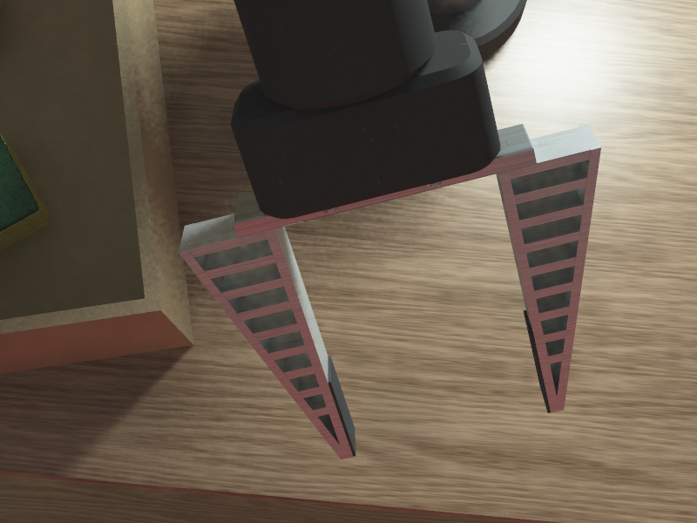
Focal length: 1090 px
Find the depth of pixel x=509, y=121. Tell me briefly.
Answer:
28.7 inches, roughly.
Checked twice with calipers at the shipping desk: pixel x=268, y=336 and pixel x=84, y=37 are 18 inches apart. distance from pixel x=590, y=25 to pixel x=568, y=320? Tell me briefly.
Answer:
17.4 inches
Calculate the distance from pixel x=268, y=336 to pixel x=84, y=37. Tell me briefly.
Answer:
From what you told me, 18 inches.
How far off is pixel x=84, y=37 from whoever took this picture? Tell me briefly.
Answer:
30.9 inches.
